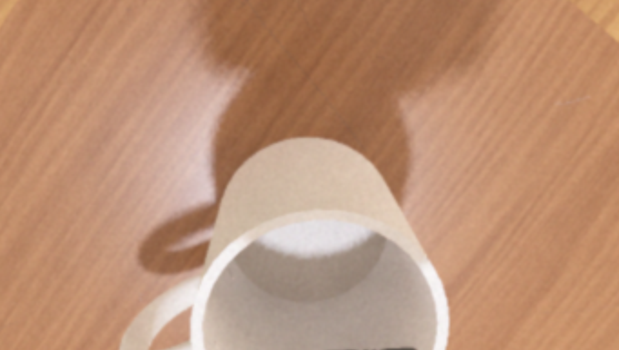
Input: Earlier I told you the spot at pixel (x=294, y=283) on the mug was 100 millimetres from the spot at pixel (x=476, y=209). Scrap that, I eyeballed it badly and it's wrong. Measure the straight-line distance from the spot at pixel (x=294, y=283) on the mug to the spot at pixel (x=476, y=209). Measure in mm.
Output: 82 millimetres
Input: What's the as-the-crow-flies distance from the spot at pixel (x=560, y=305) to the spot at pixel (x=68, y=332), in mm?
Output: 219 millimetres
